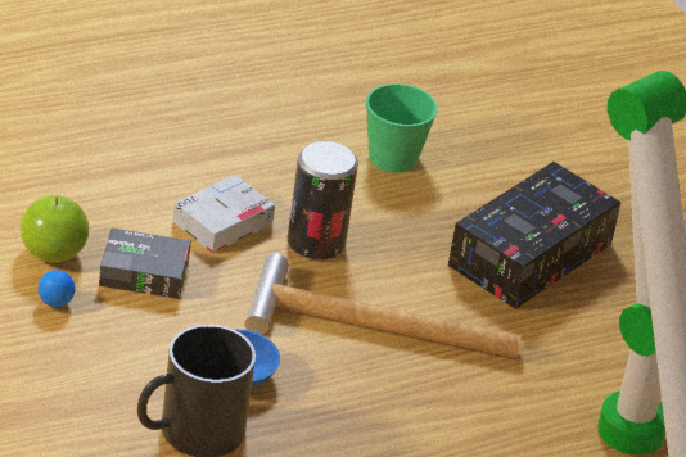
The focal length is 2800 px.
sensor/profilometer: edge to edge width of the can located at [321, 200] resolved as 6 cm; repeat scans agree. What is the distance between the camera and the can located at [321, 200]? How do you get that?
Actual size ~ 6.0 cm, as given
Edges: (293, 196), (351, 205)
Apparent size = sqrt((351 - 293)**2 + (205 - 196)**2) = 59 px
Depth = focal length * actual size / apparent size = 2800 * 6.0 / 59 = 284.7 cm
